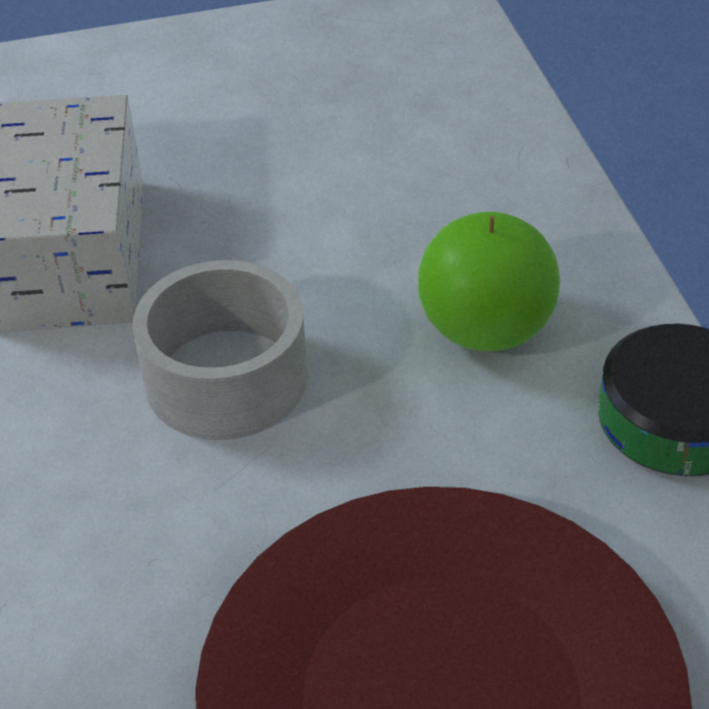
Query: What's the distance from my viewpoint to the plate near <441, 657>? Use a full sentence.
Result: The plate near <441, 657> sits 62.9 centimeters from the camera.
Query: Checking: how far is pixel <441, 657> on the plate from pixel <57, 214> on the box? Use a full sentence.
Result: From pixel <441, 657> on the plate to pixel <57, 214> on the box it is 32.6 centimeters.
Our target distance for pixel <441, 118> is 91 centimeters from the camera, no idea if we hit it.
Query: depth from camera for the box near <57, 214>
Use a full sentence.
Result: The z-distance from the camera to the box near <57, 214> is 75.9 centimeters.
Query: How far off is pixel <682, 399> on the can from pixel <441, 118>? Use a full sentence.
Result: Measured in 3D, the distance from pixel <682, 399> on the can to pixel <441, 118> is 31.9 centimeters.
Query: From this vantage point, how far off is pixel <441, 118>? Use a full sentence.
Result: Along the camera's viewing axis, pixel <441, 118> is 93.1 centimeters out.
